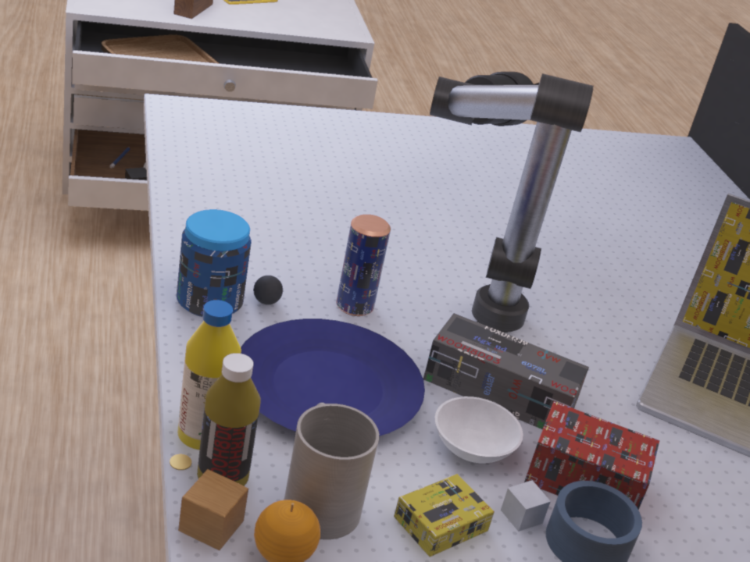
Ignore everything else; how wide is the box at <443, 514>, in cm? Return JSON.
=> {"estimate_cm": 8.8}
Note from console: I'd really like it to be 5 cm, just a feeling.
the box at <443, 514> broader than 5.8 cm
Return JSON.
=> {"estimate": true}
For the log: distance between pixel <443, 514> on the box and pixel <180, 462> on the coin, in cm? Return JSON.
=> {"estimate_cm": 28.8}
